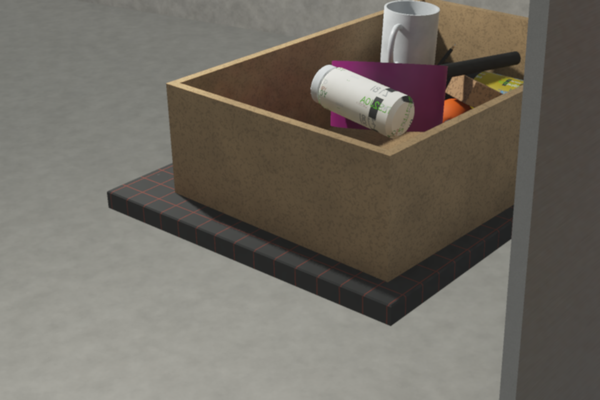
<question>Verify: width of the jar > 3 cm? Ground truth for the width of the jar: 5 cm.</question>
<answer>Yes.</answer>
